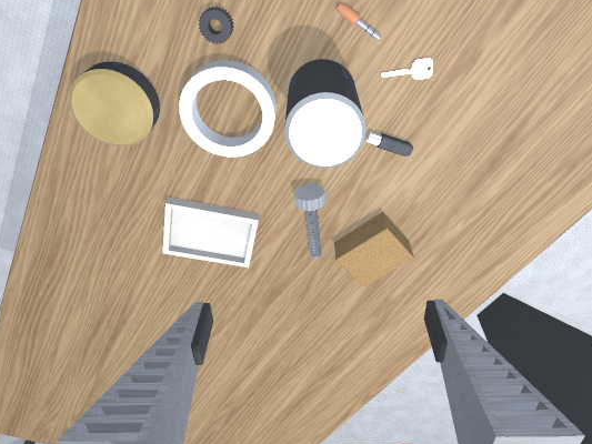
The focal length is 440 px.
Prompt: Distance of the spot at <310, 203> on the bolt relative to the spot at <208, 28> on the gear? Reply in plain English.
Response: Straight-line distance, the spot at <208, 28> on the gear to the spot at <310, 203> on the bolt: 219 millimeters.

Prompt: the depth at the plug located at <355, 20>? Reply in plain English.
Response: The plug located at <355, 20> sits 425 millimeters from the camera.

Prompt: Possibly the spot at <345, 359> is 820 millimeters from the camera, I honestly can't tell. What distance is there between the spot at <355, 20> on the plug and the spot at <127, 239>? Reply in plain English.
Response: A straight line from the spot at <355, 20> on the plug to the spot at <127, 239> would be 410 millimeters long.

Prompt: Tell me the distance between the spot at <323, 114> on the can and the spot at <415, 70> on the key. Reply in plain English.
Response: The 3D distance between the spot at <323, 114> on the can and the spot at <415, 70> on the key comes to 148 millimeters.

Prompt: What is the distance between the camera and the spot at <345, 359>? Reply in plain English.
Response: The distance from the camera to the spot at <345, 359> is 760 millimeters.

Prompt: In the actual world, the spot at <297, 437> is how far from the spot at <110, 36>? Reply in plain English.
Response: A string stretched from the spot at <297, 437> to the spot at <110, 36> would measure 817 millimeters.

